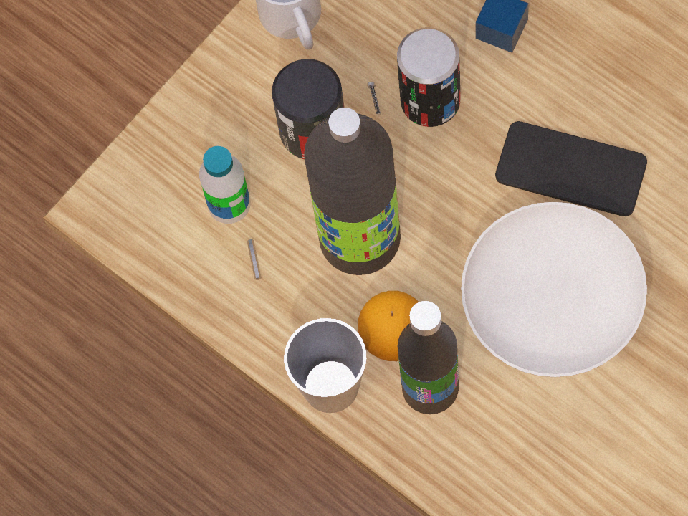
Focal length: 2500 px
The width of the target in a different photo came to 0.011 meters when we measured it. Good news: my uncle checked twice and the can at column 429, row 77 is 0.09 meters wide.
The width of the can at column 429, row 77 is 0.09 meters.
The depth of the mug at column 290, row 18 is 3.77 meters.
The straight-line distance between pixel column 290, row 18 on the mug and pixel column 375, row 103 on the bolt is 0.18 meters.
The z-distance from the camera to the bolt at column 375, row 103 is 3.78 meters.
